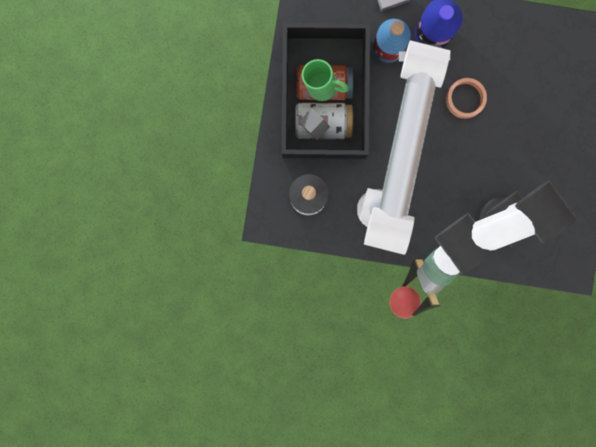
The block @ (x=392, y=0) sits 3.19 metres from the camera.
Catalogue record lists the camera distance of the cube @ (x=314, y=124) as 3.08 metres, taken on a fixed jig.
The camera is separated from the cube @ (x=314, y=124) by 3.08 metres.
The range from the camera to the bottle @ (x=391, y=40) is 3 metres.
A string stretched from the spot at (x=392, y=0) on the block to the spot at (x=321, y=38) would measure 0.19 metres.
